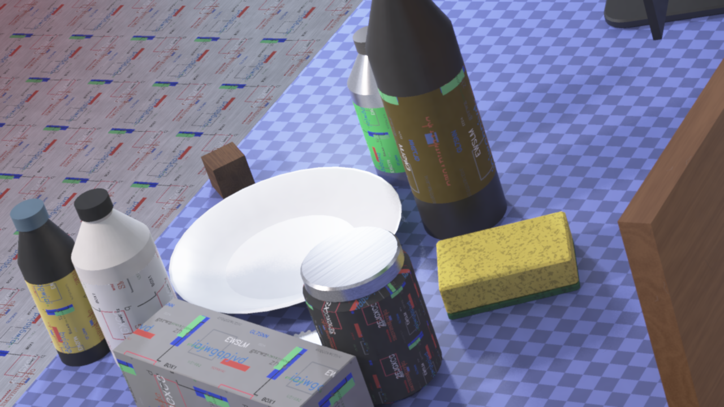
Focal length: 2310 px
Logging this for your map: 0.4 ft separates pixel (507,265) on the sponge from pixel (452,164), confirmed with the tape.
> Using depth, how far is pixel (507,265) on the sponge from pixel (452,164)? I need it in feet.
0.4
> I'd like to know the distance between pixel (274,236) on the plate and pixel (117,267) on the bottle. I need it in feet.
0.7
